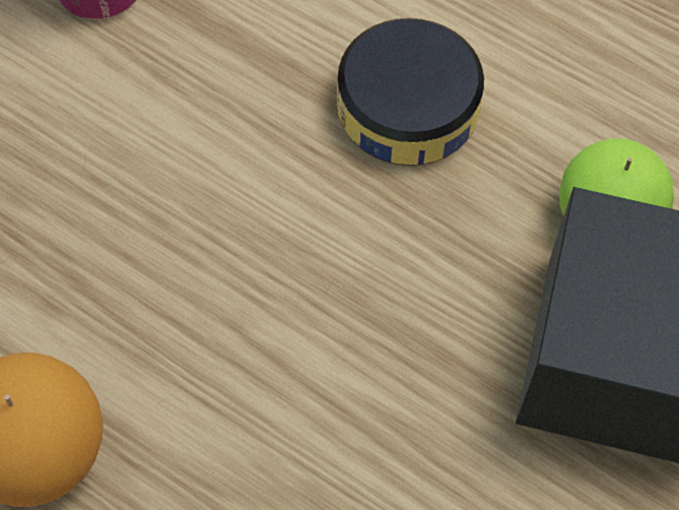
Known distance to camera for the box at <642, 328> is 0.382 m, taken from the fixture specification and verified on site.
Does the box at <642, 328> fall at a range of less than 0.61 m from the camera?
Yep.

